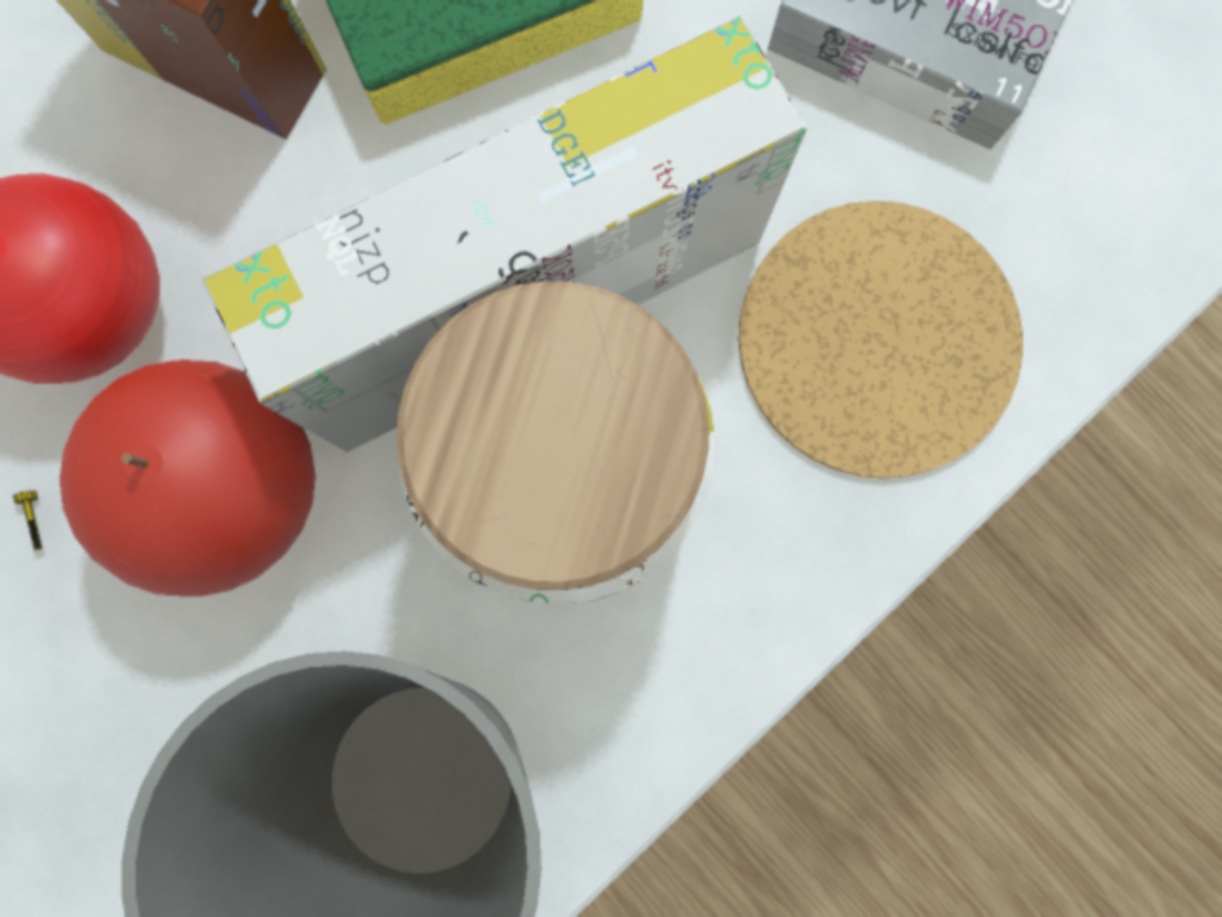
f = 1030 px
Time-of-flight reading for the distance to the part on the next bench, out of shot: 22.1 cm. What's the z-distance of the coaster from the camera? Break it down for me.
Actual size ≈ 9.4 cm
Edge pixels: (739, 340), (1022, 340)
Size in the image = 1022 - 739 = 283 px
Depth = focal length · actual size / size in the image = 1030 · 9.4 / 283 = 34.2 cm
